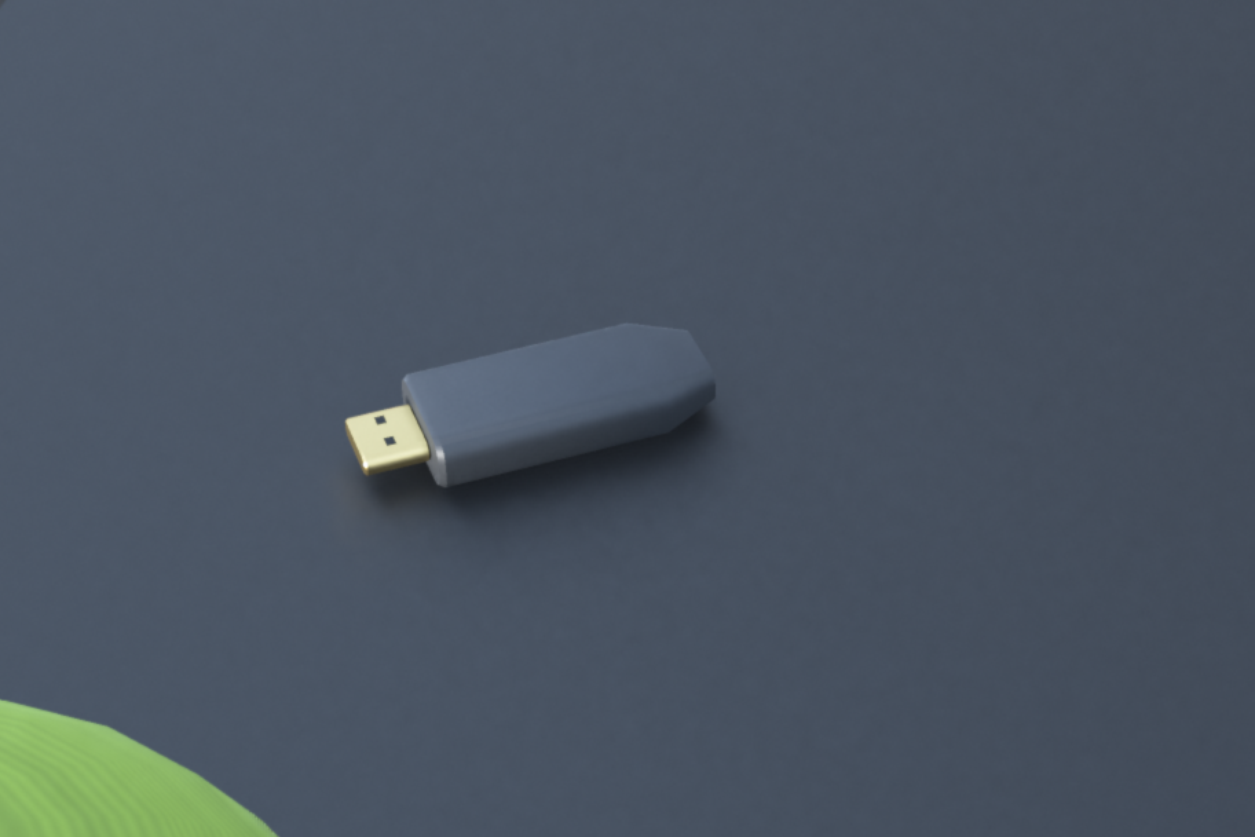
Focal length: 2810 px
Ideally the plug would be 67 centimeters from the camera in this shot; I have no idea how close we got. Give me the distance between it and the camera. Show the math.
Actual size ≈ 3.8 cm
Edges: (354, 448), (706, 362)
Size in the image = √((706 - 354)² + (448 - 362)²) = 362 px
Depth = focal length × actual size / size in the image = 2810 × 3.8 / 362 = 29.5 cm
